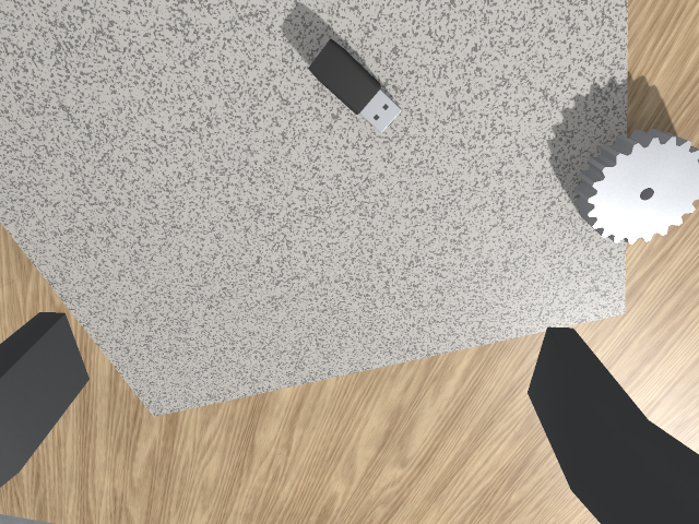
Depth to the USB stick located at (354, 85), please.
164 millimeters.

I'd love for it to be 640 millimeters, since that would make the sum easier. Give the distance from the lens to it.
164 millimeters.

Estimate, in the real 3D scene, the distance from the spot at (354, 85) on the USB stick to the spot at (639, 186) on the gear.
123 millimeters.

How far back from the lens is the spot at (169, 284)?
222 millimeters.

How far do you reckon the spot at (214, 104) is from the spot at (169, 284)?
96 millimeters.

